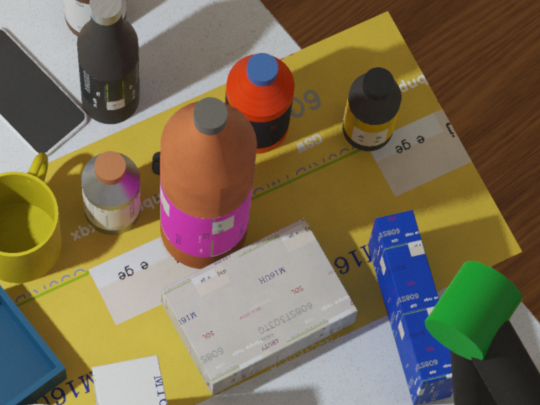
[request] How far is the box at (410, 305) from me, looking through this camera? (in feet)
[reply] 7.1 feet
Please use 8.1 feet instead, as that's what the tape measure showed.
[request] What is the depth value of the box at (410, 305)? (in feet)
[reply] 8.1 feet
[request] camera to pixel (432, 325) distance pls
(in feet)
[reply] 6.6 feet
